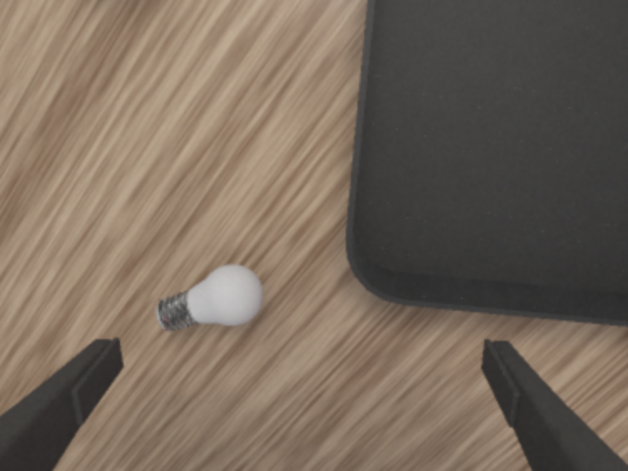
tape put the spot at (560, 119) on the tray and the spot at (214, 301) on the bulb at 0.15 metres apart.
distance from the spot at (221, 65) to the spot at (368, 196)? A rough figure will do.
Around 0.08 metres.
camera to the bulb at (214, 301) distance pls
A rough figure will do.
Around 0.19 metres.
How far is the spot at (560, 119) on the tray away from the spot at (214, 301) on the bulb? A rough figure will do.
0.15 metres.
